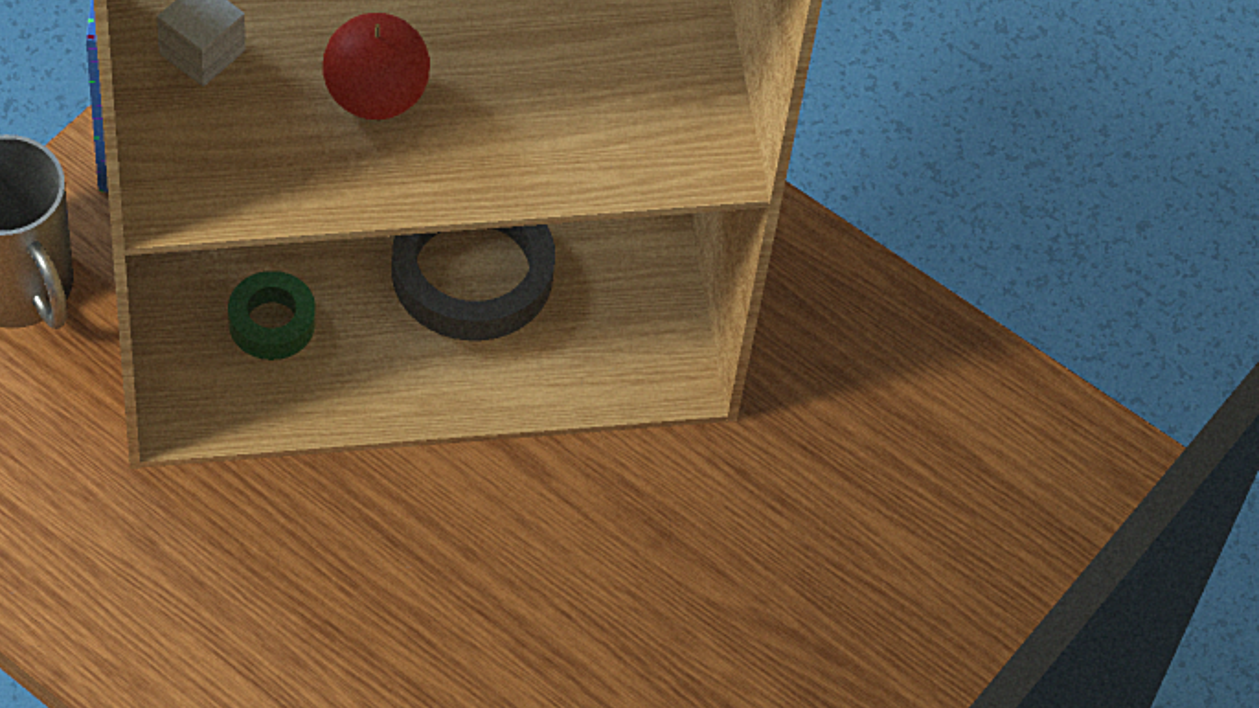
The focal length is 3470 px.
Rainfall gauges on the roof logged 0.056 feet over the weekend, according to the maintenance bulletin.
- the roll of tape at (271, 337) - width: 0.2 feet
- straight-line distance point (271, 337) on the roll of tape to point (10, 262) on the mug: 0.6 feet
